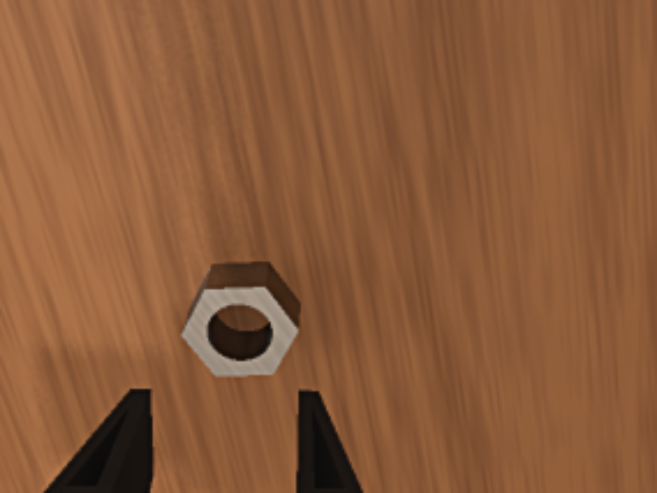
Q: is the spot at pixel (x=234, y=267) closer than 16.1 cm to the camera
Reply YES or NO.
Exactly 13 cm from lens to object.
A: YES.
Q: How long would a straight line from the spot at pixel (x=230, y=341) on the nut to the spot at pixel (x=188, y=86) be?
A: Straight line: 3.9 cm.
